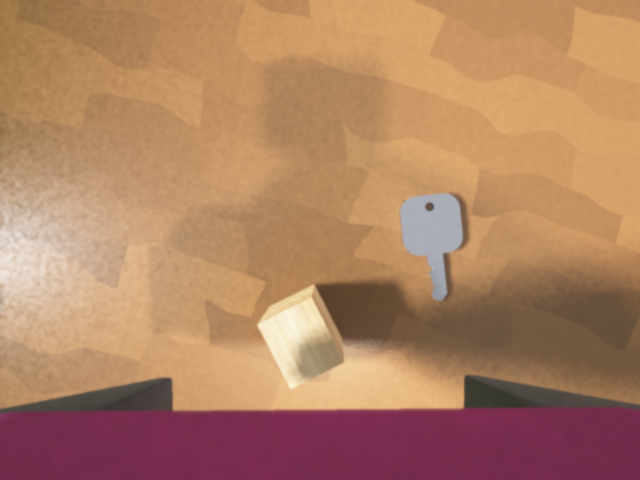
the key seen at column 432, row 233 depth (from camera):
0.2 m
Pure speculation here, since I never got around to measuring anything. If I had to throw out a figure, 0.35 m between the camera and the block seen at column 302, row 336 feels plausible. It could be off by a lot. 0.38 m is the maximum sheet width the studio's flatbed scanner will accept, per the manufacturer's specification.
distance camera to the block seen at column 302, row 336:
0.17 m
